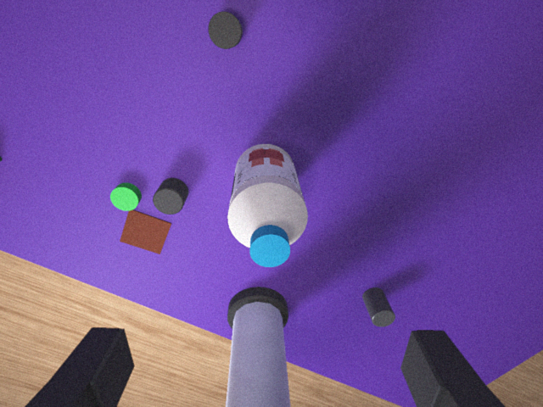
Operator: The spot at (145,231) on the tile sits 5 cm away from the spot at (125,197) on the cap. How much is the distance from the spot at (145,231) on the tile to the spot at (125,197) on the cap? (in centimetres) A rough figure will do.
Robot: 5 cm
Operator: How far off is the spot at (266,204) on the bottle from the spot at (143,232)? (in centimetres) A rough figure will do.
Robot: 19 cm
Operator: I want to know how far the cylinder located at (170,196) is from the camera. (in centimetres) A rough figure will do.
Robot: 29 cm
